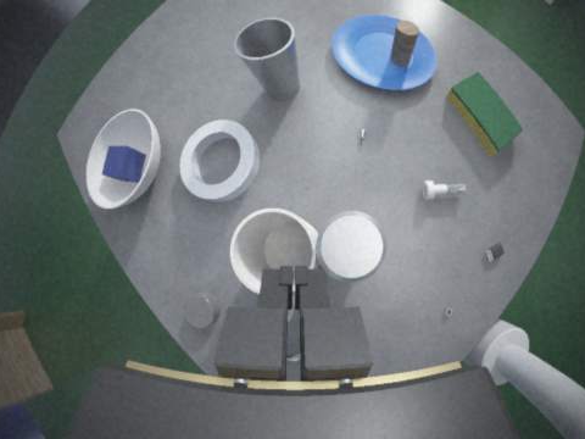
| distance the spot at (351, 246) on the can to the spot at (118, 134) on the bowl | 42 cm |
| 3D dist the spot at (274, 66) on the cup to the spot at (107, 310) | 167 cm |
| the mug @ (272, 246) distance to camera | 33 cm |
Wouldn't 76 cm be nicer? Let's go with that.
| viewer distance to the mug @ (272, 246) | 33 cm |
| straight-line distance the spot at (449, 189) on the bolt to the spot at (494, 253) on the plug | 11 cm |
